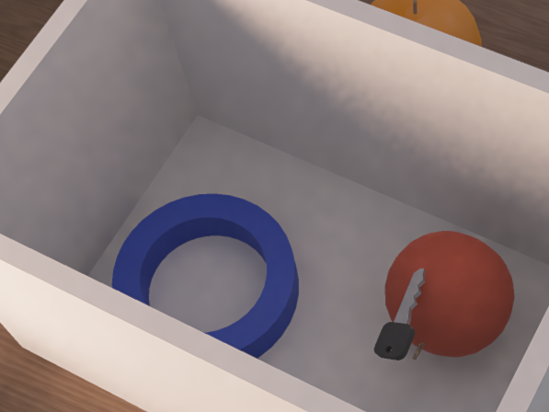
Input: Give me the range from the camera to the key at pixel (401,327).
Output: 57.4 cm.
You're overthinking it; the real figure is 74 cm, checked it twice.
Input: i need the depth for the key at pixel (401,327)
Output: 74 cm.
